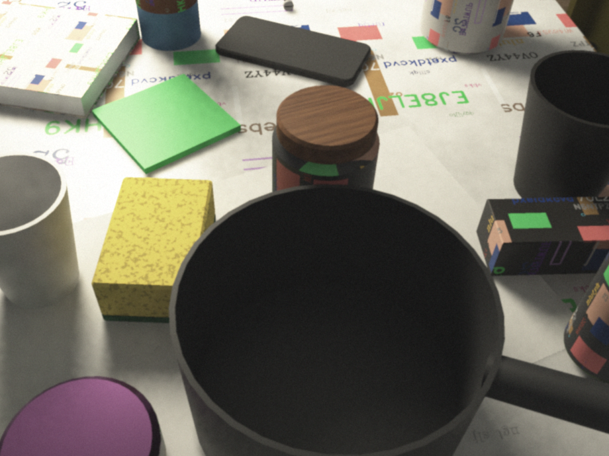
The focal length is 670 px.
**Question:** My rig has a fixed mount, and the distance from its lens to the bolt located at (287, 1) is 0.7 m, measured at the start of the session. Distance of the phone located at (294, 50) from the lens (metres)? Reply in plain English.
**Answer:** Relative to the camera, the phone located at (294, 50) sits at a depth of 0.644 m.

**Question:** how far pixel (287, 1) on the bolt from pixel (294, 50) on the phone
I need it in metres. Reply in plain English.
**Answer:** Pixel (287, 1) on the bolt and pixel (294, 50) on the phone are 0.087 m apart.

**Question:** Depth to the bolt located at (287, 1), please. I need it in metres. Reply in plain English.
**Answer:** The z-distance from the camera to the bolt located at (287, 1) is 0.7 m.

